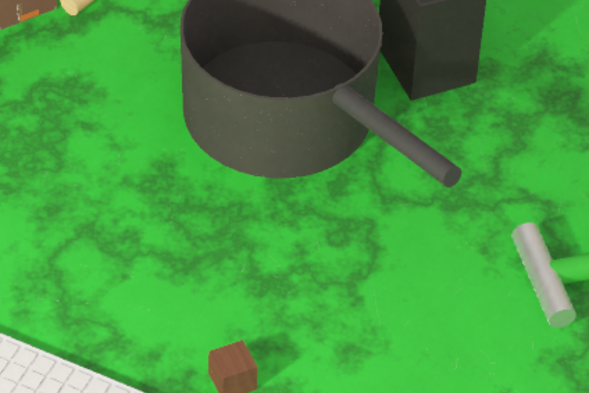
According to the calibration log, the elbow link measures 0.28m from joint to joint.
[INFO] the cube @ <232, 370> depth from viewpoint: 2.17m
